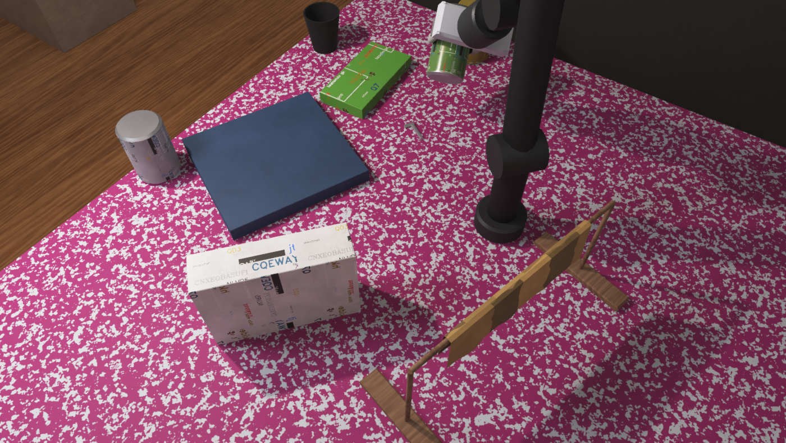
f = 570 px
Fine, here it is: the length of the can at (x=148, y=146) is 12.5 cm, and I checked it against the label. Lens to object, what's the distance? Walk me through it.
True size ≈ 12.5 cm (your figure)
Endpoints: (131, 112), (166, 181)
Size in pixels = √((166 - 131)² + (181 - 112)²) = 77 px
Depth = focal length · true size / size in pixels = 570 · 12.5 / 77 = 92.5 cm
